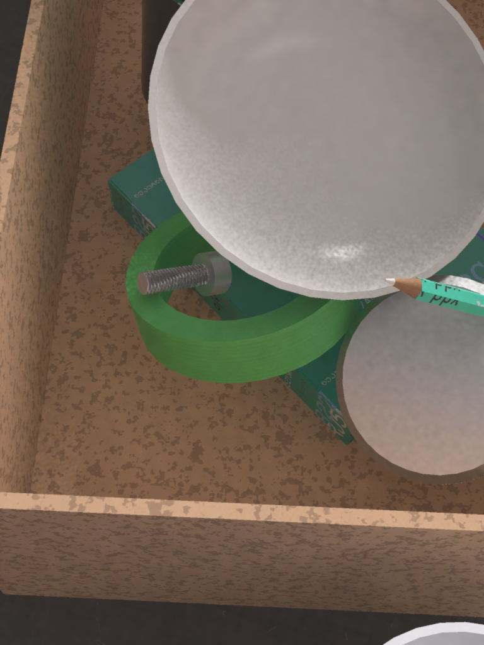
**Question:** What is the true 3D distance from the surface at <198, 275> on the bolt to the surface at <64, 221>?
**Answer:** Just about 10 centimetres.

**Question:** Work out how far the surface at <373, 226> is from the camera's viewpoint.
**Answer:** About 44 centimetres from the camera.

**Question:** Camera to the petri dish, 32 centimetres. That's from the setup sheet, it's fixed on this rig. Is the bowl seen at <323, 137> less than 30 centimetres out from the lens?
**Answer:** No.

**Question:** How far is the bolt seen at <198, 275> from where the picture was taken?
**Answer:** Its depth is about 45 centimetres.

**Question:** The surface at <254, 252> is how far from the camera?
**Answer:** The surface at <254, 252> sits about 42 centimetres away.

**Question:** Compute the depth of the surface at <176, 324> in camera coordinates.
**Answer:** The camera is 43 centimetres from the surface at <176, 324>.

